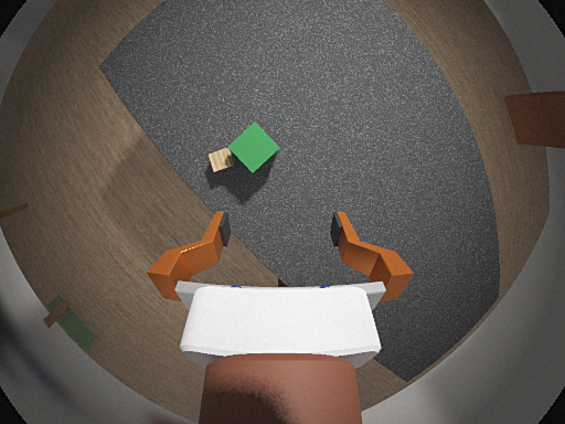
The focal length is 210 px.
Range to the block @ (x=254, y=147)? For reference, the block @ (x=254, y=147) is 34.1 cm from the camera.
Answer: 34.1 cm.
